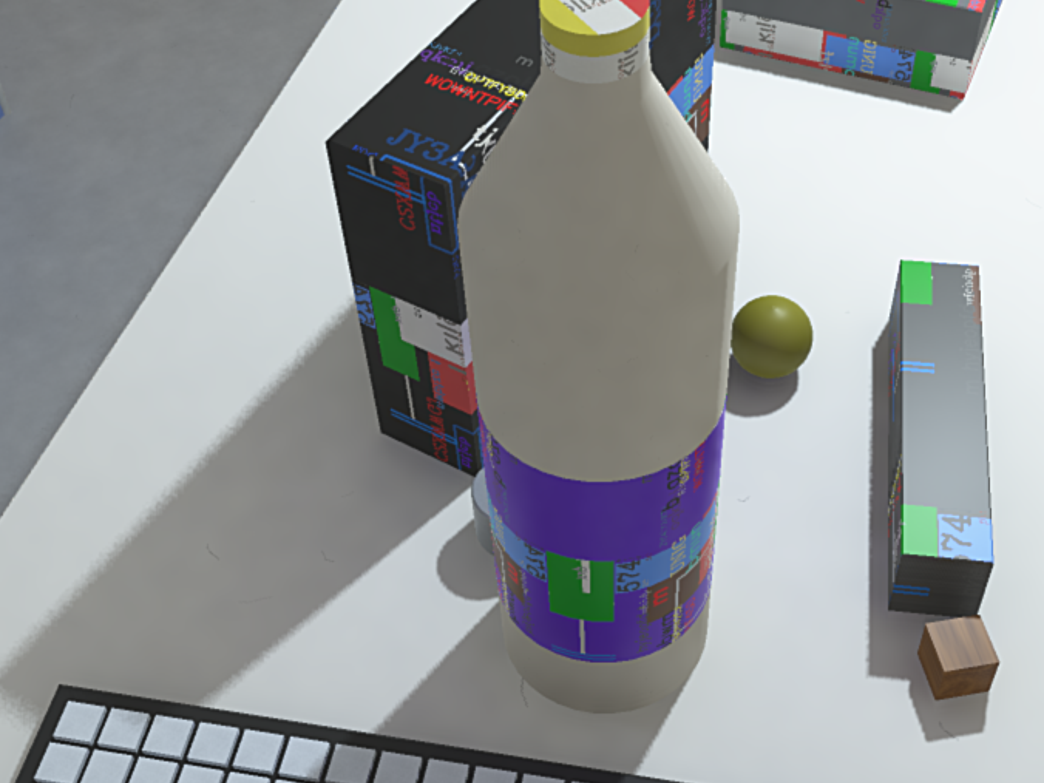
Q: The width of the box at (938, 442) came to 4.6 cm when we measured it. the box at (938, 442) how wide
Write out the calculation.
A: True size = 4.6 cm (your figure)
So the width is 4.6 cm.
